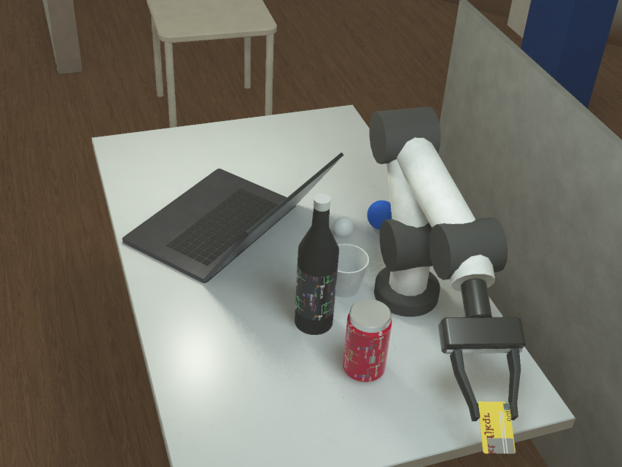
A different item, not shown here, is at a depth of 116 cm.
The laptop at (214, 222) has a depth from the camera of 190 cm.
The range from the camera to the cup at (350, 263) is 177 cm.
